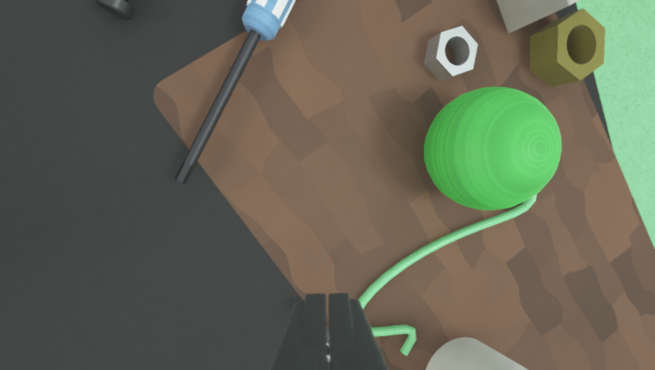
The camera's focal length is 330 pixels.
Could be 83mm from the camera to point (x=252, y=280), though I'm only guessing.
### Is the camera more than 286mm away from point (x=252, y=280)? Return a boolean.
False

